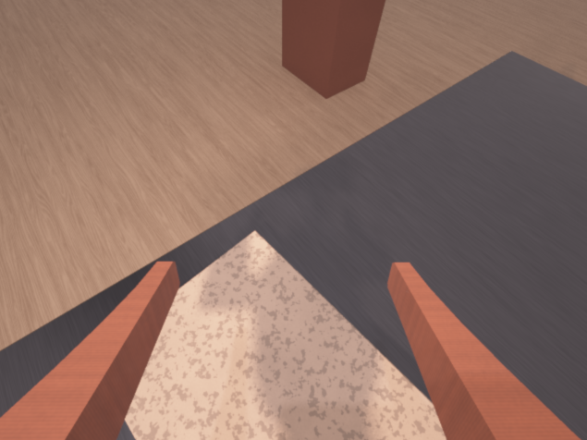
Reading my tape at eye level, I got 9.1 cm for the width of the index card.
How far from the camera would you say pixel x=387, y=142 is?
35.4 cm
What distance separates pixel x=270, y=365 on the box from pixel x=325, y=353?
3.4 cm
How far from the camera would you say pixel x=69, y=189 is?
115.1 cm
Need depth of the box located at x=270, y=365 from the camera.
17.3 cm
